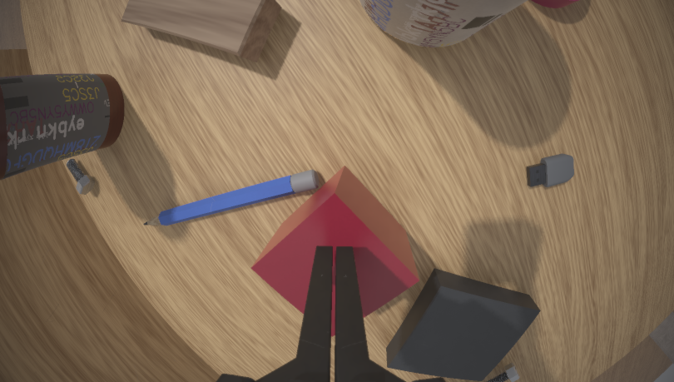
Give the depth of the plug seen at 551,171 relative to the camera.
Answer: 0.136 m
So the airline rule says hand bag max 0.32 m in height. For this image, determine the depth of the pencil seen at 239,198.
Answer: 0.159 m
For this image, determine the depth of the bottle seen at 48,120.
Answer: 0.097 m
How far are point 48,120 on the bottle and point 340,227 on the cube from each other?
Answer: 0.17 m
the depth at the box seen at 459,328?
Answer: 0.158 m
